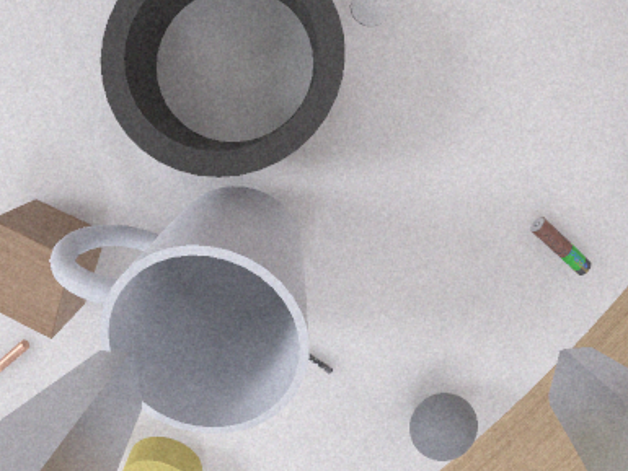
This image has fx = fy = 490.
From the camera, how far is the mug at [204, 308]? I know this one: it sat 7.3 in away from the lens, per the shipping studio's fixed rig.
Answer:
7.3 in
